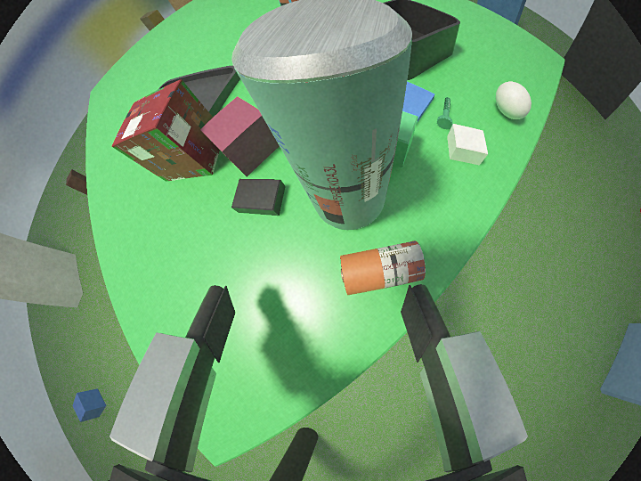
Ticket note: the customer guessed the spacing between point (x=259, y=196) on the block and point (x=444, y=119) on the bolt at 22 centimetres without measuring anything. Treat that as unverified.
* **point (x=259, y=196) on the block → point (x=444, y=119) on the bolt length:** 16.7 centimetres.
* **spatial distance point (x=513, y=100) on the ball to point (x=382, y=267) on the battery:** 20.3 centimetres.
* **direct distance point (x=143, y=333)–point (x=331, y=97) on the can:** 26.2 centimetres.
